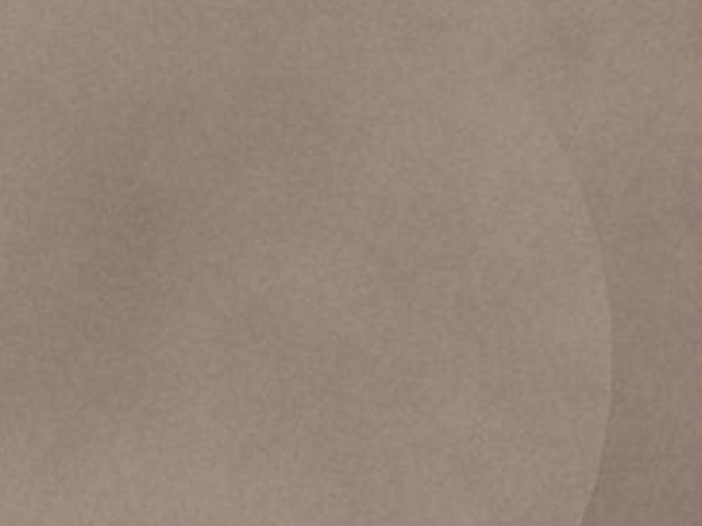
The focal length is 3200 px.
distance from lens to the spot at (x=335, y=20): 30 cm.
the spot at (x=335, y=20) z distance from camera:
30 cm
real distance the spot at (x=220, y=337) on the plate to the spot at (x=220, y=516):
1.7 cm
